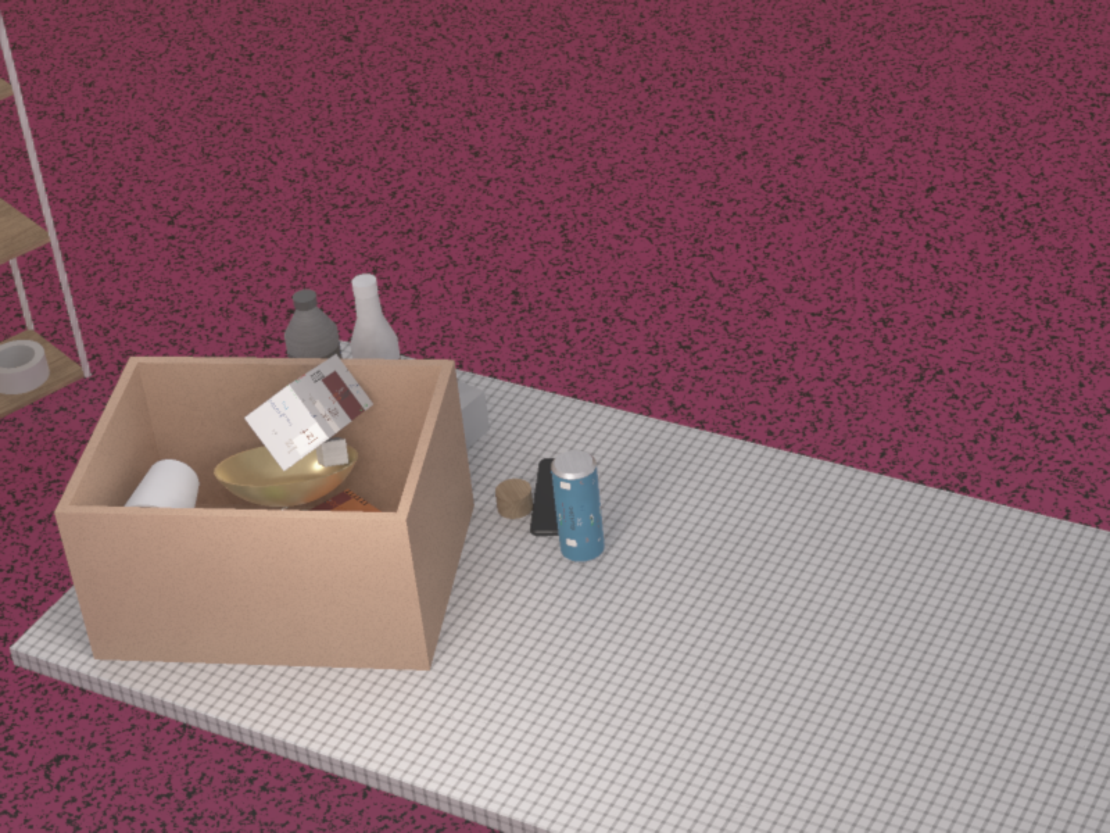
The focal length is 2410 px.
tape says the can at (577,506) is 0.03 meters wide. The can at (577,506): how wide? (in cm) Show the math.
Physical size ≈ 3.0 cm (given)
There's nothing to calculate: the width is 3.0 cm.
